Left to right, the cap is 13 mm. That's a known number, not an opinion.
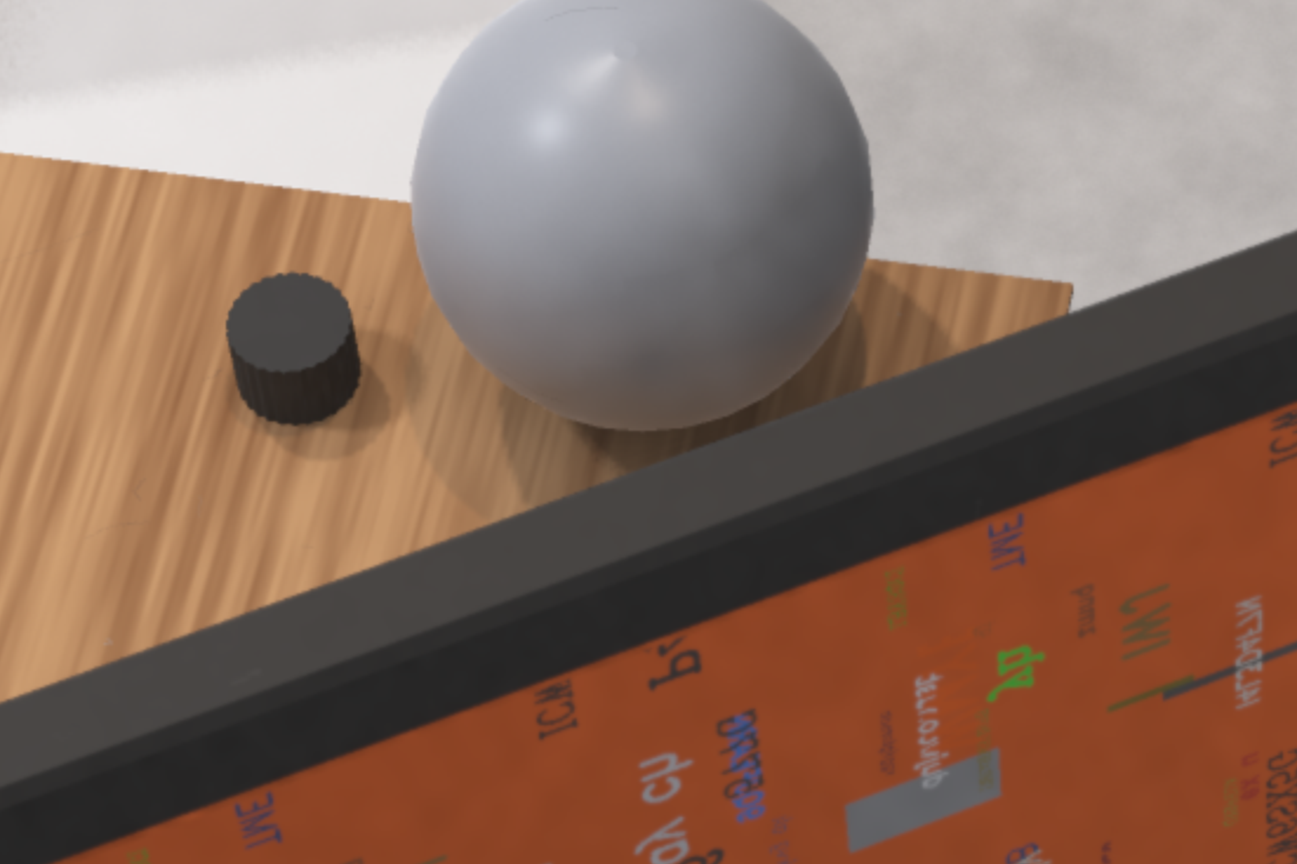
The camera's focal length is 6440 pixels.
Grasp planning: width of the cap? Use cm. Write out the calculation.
Actual size: about 1.3 cm (as stated)
No estimate is needed, so the answer is 1.3 cm.
